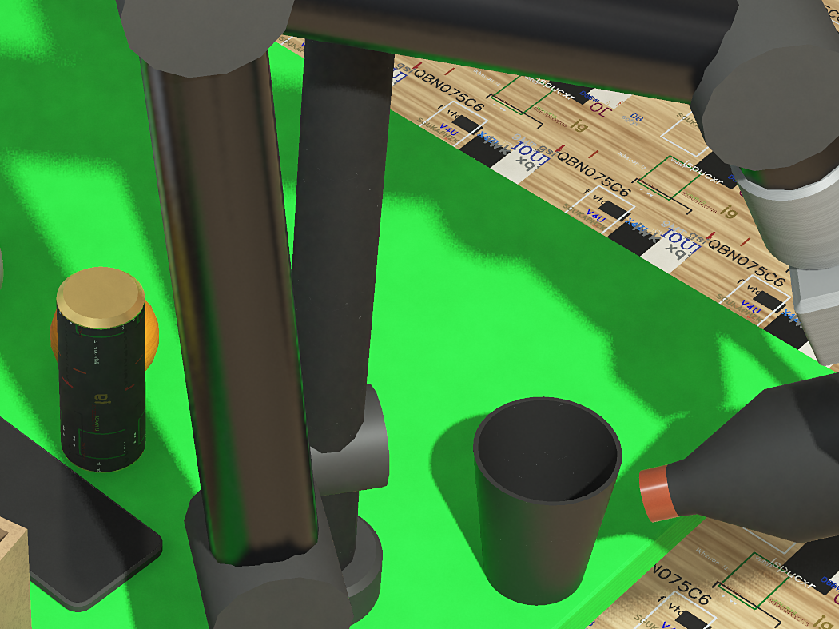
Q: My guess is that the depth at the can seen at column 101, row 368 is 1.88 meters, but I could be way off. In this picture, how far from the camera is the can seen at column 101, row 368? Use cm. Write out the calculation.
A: True span: about 5.2 cm
Edge pixels: (58, 370), (144, 369)
Apparent span = sqrt((144 - 58)^2 + (370 - 369)^2) = 86 px
Focal length: about 3270 px
Depth = focal length * true span / apparent span = 3270 * 5.2 / 86 = 197.7 cm
